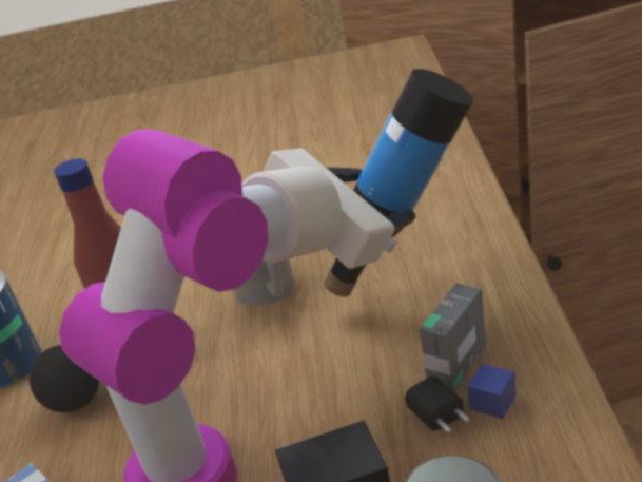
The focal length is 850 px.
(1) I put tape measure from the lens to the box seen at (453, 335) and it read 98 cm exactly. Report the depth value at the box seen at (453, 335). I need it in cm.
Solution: 98 cm
